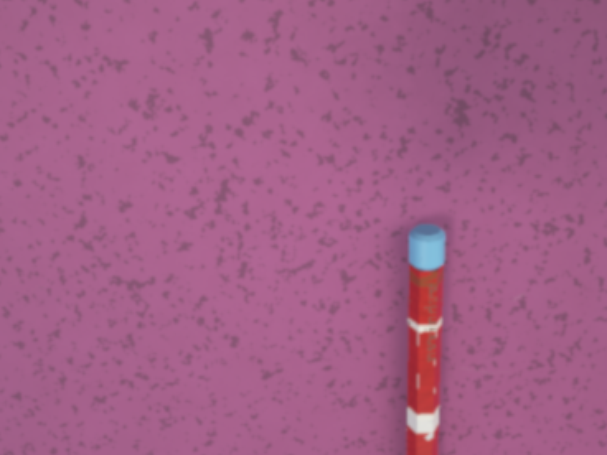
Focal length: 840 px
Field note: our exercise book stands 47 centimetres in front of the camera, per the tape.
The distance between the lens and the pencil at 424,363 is 20 centimetres.
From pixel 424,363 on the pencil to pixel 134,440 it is 8 centimetres.
